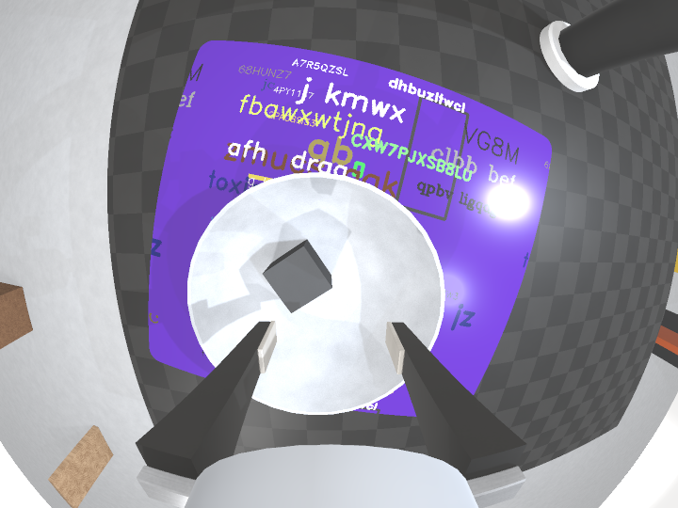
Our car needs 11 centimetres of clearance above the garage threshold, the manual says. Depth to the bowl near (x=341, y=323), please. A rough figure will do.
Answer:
25 centimetres
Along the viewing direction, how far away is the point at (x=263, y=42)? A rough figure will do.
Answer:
20 centimetres
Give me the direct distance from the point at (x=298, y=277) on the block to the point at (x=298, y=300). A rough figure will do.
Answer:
2 centimetres
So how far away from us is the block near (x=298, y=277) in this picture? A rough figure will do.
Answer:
20 centimetres
